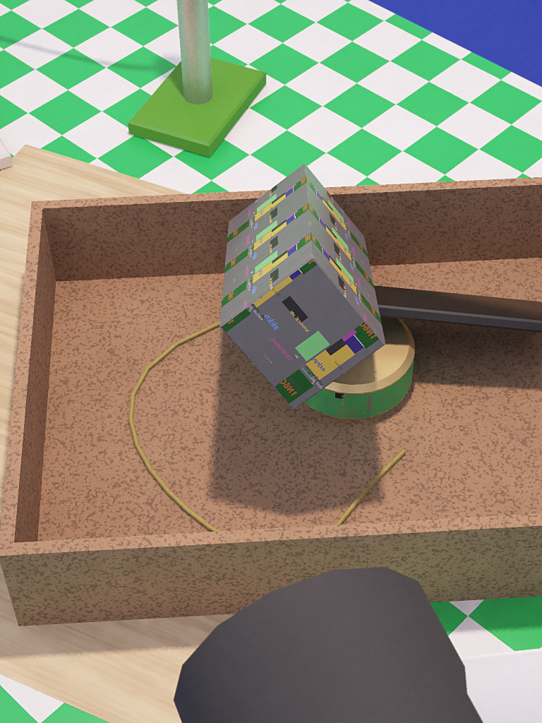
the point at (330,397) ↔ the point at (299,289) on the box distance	0.138 m
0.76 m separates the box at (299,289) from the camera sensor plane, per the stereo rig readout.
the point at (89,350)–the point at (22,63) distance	0.362 m
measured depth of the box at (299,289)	0.76 m
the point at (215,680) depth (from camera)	0.385 m
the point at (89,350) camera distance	0.942 m
